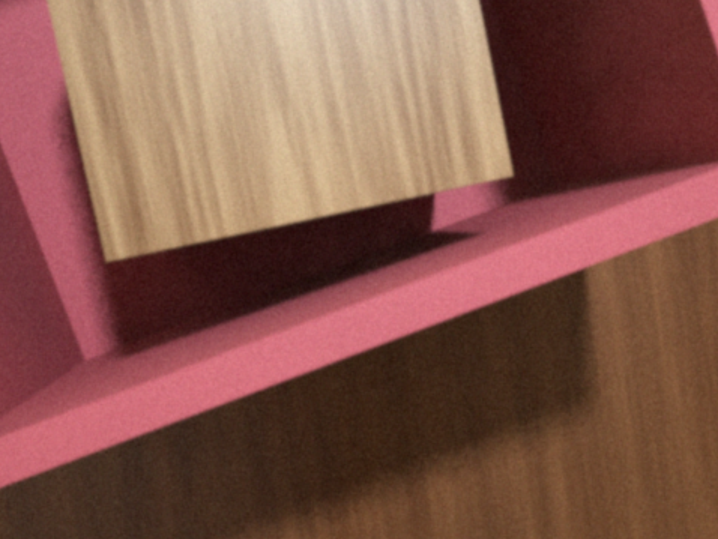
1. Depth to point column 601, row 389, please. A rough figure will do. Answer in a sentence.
Seen from the camera, point column 601, row 389 lies at a depth of 16 cm.
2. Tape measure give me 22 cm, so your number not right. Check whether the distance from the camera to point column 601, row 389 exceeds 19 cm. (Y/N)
Y
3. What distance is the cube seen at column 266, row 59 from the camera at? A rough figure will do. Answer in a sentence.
Seen from the camera, the cube seen at column 266, row 59 lies at a depth of 13 cm.
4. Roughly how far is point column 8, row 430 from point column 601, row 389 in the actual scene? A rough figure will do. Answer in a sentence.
The direct distance between point column 8, row 430 and point column 601, row 389 works out to 16 cm.
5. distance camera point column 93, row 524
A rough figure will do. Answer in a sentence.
The camera is separated from point column 93, row 524 by 21 cm.
